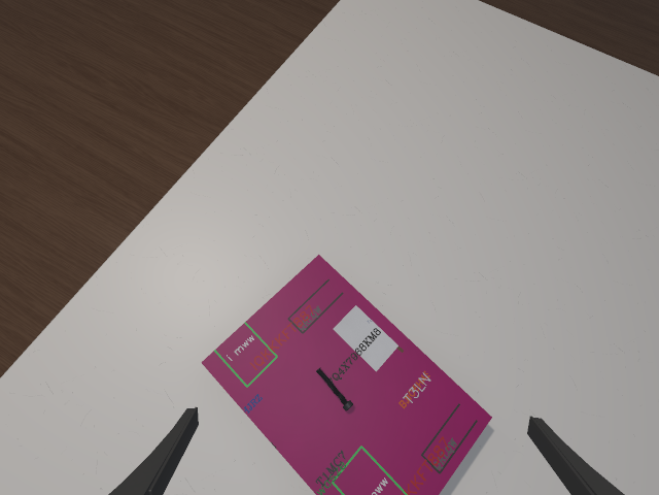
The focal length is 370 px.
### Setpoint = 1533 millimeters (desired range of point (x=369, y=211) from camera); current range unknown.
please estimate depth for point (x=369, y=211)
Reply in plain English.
About 450 millimeters.

